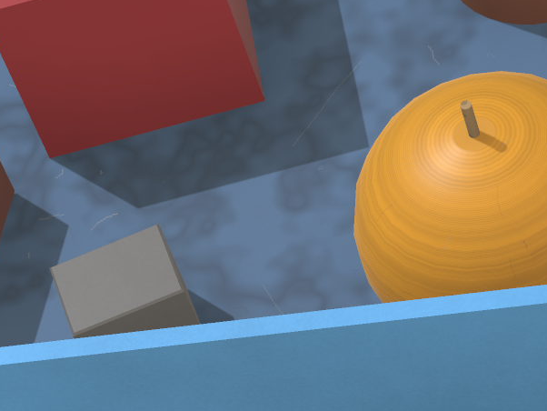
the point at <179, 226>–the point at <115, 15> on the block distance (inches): 2.2
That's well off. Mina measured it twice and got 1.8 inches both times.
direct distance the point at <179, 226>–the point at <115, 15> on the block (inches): 1.8
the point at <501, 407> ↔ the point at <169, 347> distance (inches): 2.4
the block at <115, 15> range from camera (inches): 24.9
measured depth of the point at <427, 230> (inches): 22.4
